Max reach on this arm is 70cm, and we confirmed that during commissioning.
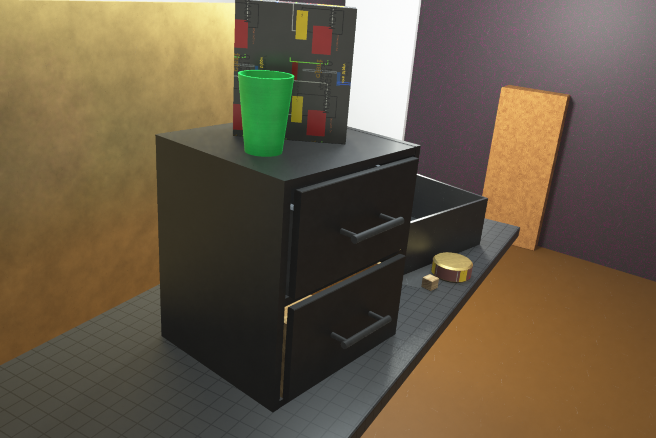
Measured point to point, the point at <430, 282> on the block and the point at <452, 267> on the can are 7cm apart.
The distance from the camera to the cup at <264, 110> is 78.9cm.
